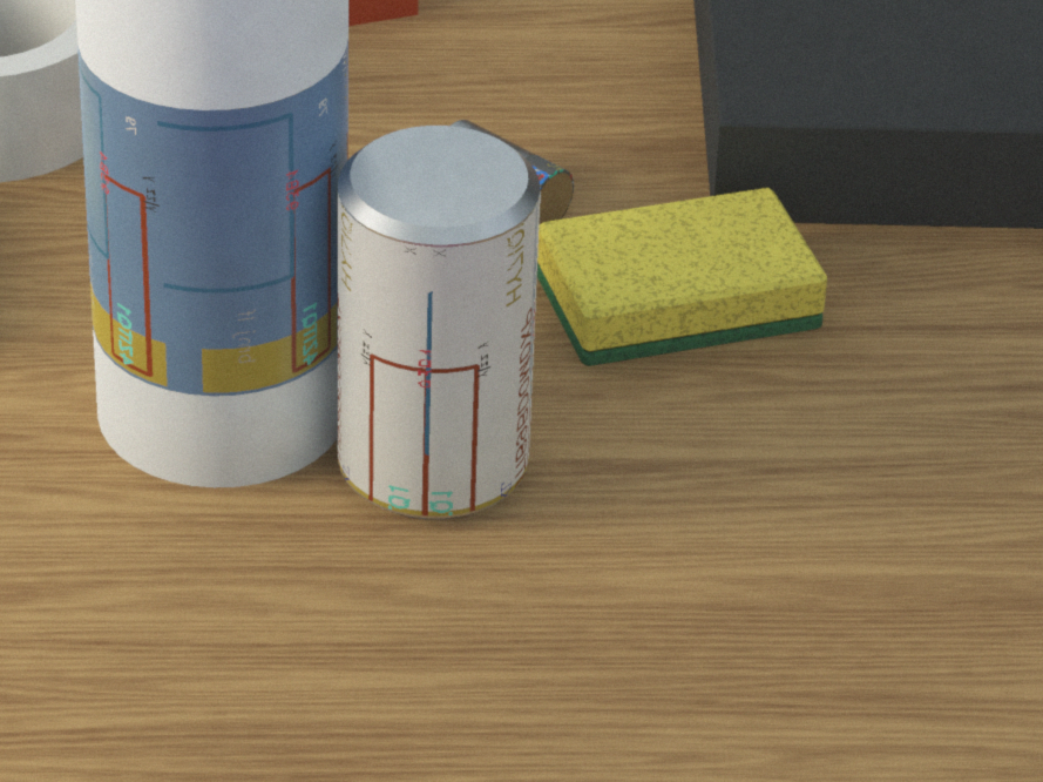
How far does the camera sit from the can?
112.7 cm

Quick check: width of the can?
6.5 cm

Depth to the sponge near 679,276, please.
125.6 cm

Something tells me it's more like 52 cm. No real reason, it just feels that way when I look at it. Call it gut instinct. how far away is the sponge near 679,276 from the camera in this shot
125.6 cm

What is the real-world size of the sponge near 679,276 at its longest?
9.8 cm

